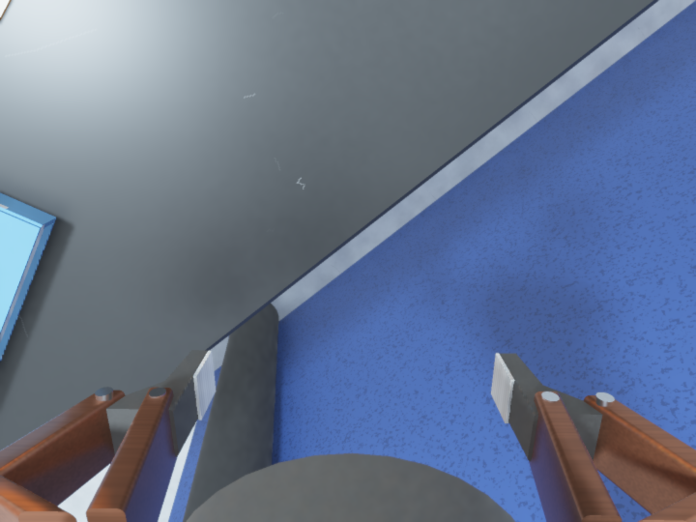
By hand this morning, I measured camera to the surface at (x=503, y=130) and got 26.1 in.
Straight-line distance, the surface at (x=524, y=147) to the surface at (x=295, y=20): 22.8 in.
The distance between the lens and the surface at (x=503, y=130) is 26.1 in.
